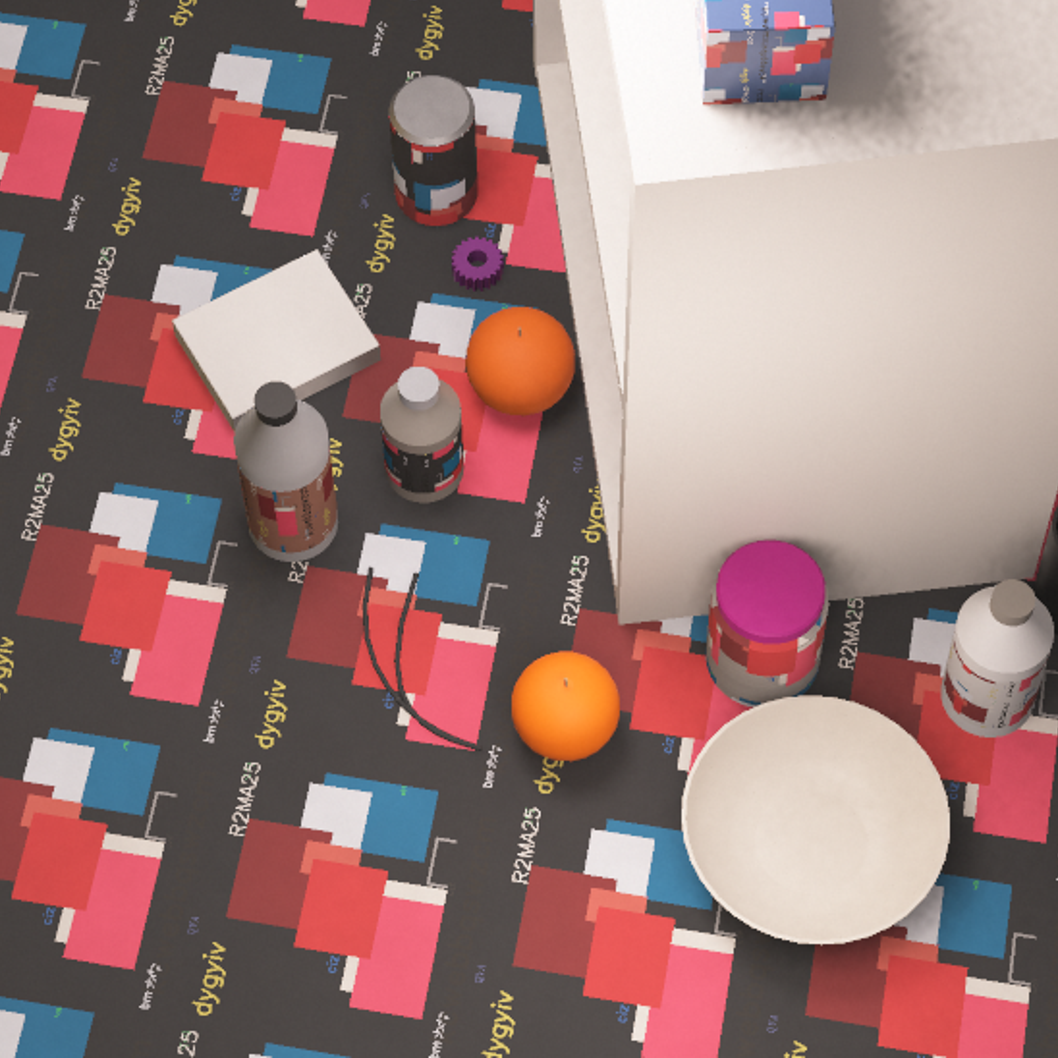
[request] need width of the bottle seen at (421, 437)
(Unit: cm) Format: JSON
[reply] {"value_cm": 6}
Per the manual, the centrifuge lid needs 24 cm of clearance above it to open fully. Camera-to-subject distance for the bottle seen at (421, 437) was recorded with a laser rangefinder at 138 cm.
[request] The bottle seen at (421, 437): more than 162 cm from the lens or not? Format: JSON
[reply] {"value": false}
